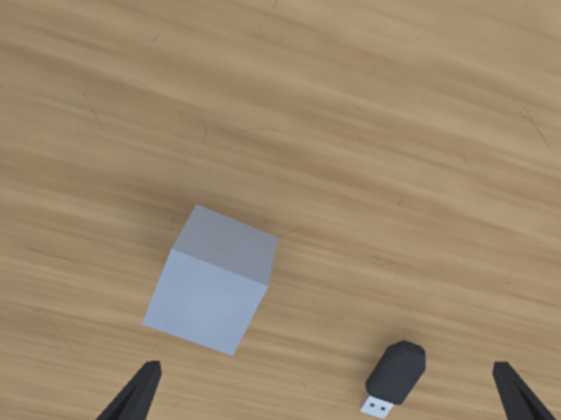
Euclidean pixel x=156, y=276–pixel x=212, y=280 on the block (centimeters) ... 4.8
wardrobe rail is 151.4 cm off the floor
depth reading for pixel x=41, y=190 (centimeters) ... 19.2
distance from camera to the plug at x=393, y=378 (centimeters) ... 20.4
